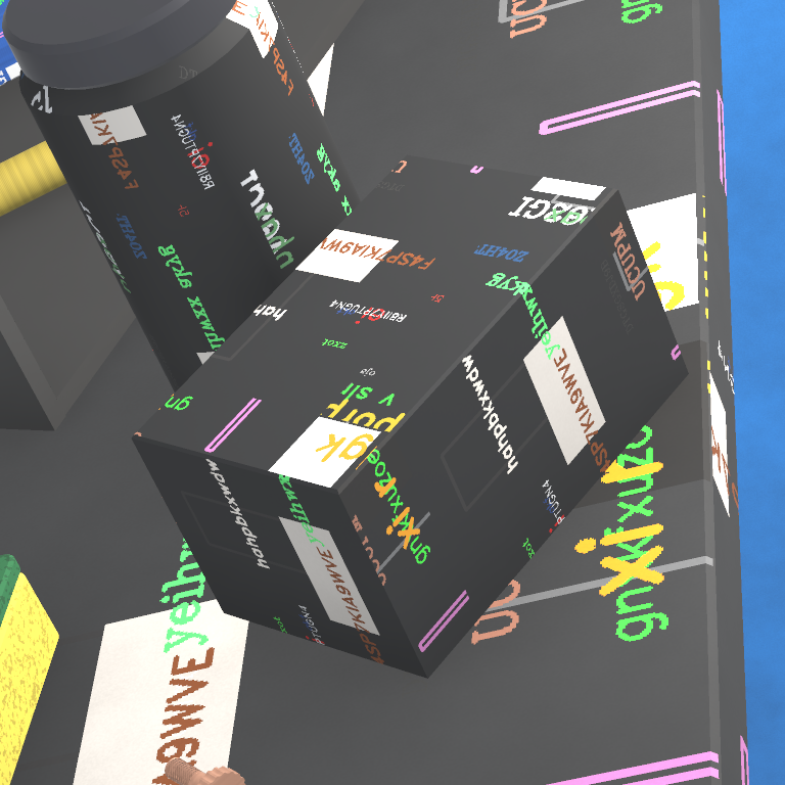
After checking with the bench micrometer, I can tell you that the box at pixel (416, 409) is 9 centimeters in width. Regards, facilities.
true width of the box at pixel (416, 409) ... 9 centimeters.
